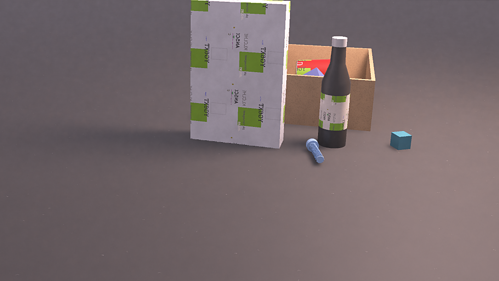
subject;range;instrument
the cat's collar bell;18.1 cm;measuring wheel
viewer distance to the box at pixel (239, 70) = 116.4 cm
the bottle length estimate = 23.5 cm
